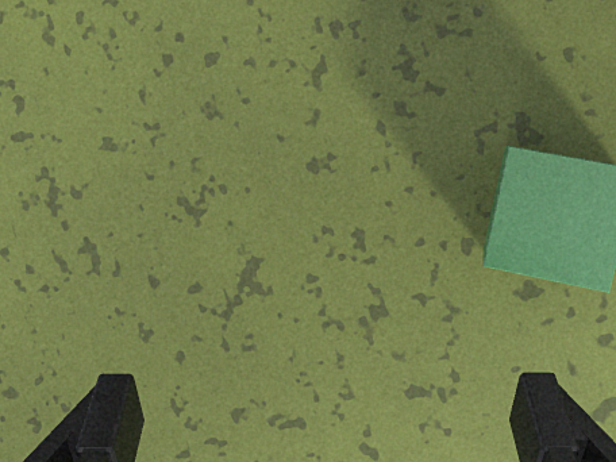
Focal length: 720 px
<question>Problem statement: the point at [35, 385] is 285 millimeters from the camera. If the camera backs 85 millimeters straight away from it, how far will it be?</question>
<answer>That comes to 370 millimeters.</answer>
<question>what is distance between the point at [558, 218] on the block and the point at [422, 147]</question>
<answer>It comes to 57 millimeters.</answer>
